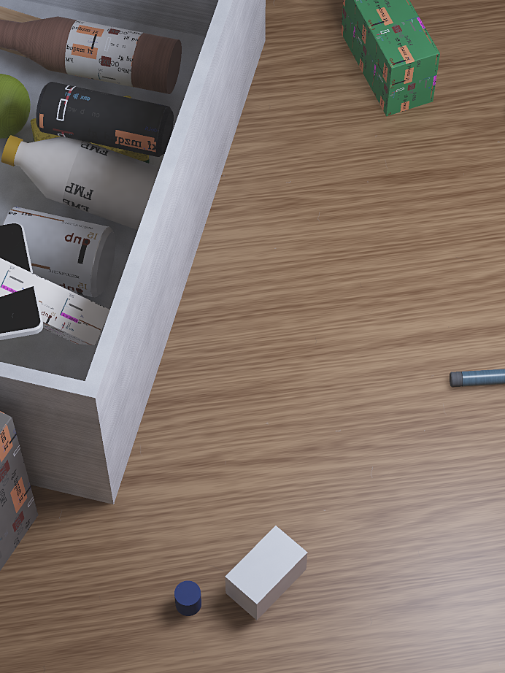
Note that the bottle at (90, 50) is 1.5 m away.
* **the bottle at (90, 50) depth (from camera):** 1.5 m
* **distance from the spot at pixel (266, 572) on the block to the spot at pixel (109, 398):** 0.2 m
